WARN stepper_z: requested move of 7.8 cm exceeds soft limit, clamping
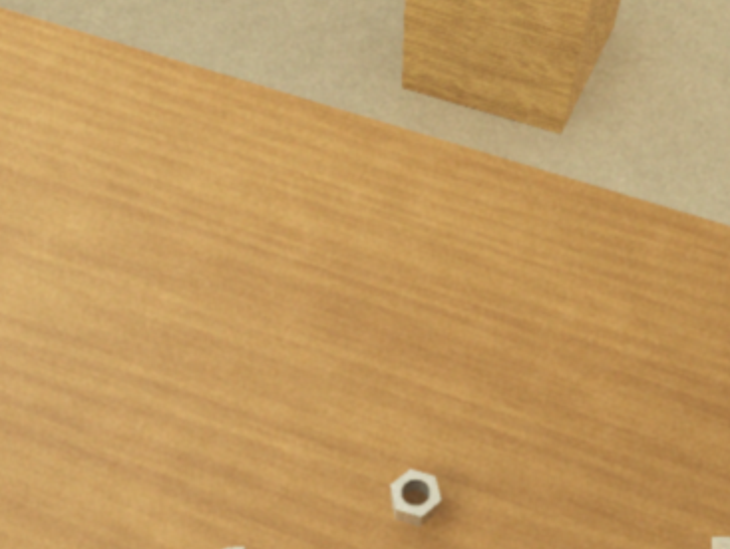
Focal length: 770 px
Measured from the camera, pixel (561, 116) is 160.7 cm away.
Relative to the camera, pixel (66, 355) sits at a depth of 26.3 cm.
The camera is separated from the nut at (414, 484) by 22.3 cm.
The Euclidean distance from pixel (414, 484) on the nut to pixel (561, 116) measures 149.6 cm.
